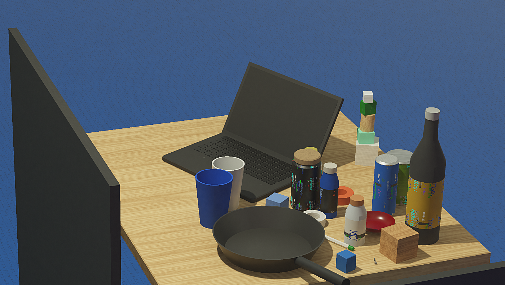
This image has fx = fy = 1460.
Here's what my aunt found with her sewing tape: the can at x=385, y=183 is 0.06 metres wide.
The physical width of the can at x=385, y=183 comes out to 0.06 metres.
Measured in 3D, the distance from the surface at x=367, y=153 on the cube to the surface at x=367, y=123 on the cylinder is 0.09 metres.
